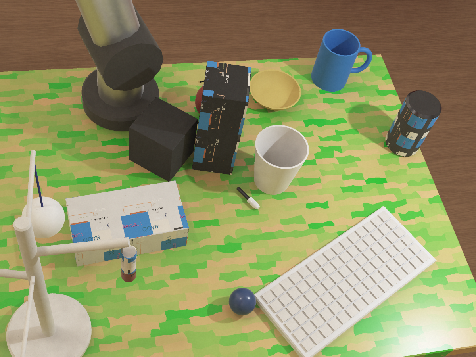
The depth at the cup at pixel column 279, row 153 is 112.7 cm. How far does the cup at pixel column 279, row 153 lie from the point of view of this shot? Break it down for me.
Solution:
Distance ≈ 112.7 cm (your figure)
So the depth is 112.7 cm.
